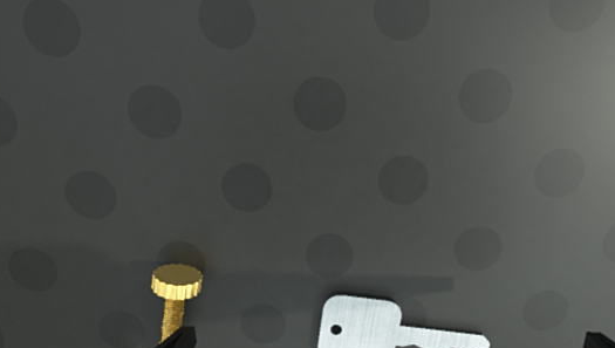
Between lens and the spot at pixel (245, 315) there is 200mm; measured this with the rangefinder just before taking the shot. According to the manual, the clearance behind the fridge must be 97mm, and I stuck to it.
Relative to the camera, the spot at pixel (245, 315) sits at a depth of 200mm.
